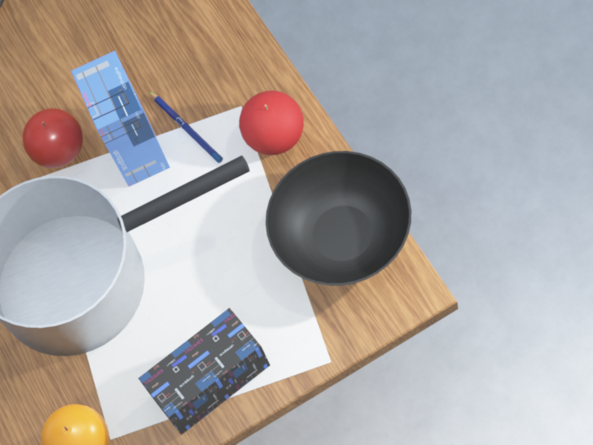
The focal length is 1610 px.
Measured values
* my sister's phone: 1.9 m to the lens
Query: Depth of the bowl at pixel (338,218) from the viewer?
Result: about 2.05 m
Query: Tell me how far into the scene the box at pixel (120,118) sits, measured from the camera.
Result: about 1.96 m
